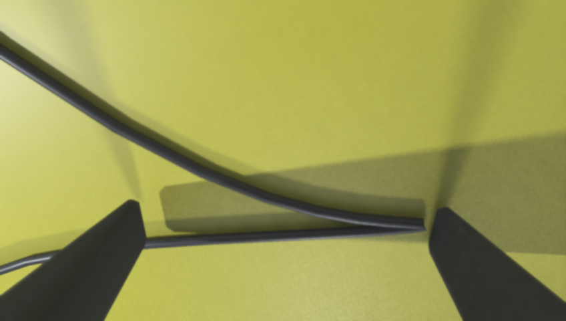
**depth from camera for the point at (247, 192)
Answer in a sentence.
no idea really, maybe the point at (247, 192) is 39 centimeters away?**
The camera is 9.4 centimeters from the point at (247, 192).

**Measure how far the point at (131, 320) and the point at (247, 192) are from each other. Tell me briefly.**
Close to 7.8 centimeters.

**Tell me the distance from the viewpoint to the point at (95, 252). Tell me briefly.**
Maybe 7.6 centimeters.

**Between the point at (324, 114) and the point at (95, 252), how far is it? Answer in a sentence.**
I'd say 6.1 centimeters.

